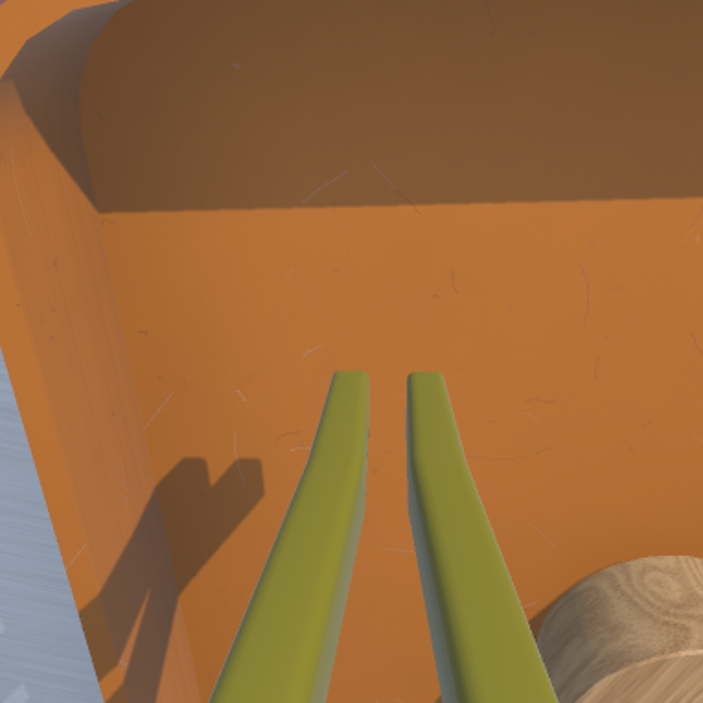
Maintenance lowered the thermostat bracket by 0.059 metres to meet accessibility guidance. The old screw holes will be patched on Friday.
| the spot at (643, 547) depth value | 0.184 metres |
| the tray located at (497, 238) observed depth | 0.149 metres |
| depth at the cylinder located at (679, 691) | 0.166 metres |
